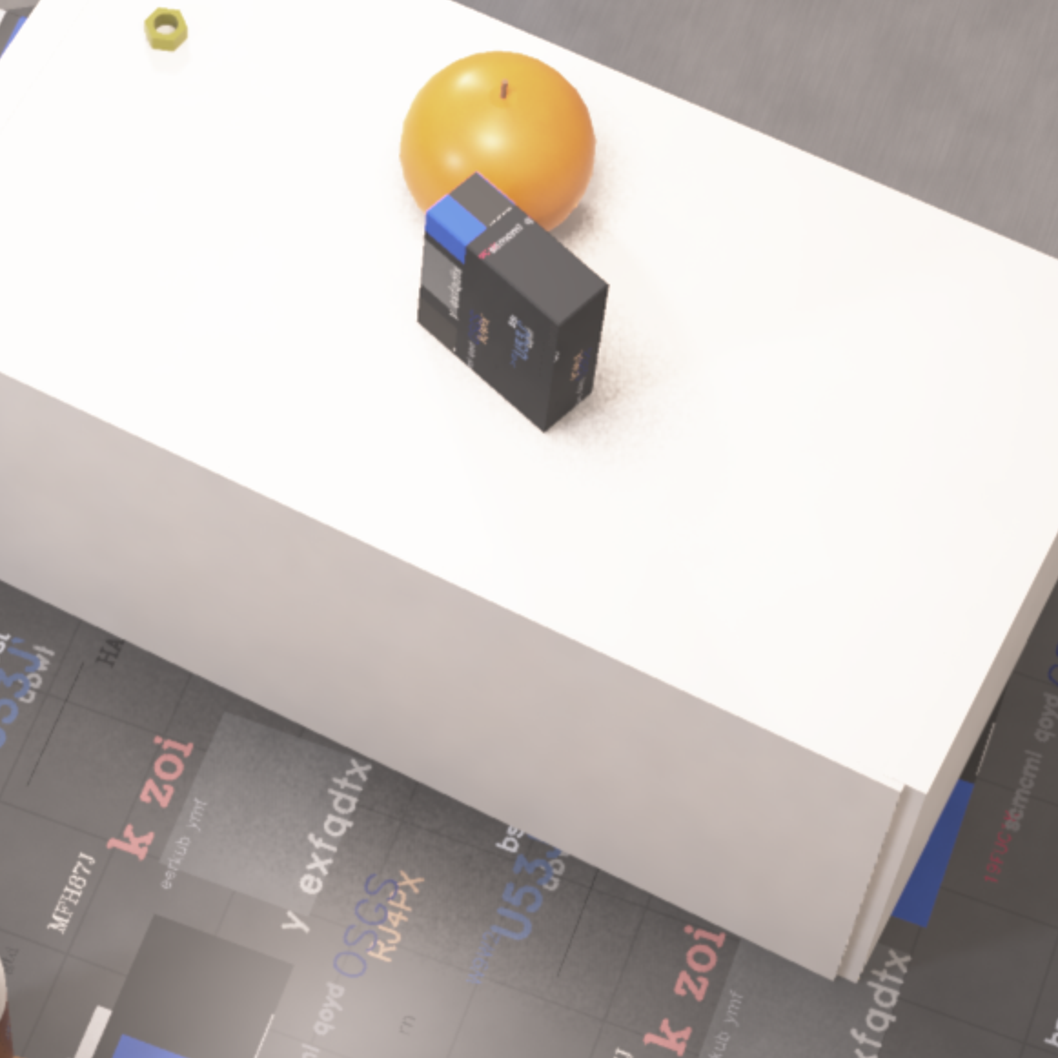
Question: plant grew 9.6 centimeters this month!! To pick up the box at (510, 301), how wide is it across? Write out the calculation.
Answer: Depth ≈ 155.0 cm
Endpoints: (424, 225), (594, 374)
Size in the image = √((594 − 424)² + (374 − 225)²) = 226 px
Focal length ≈ 4040 px
Physical size = depth × size in the image ÷ focal length = 155.0 × 226 ÷ 4040 = 8.7 cm
